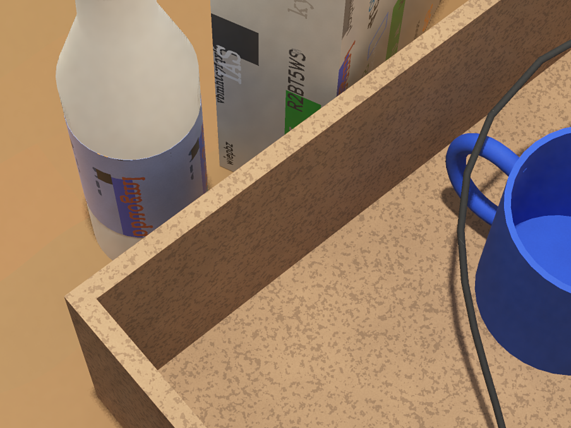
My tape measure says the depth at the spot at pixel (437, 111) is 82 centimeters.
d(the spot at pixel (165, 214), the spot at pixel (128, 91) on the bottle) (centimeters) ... 12.6
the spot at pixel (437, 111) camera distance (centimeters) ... 82
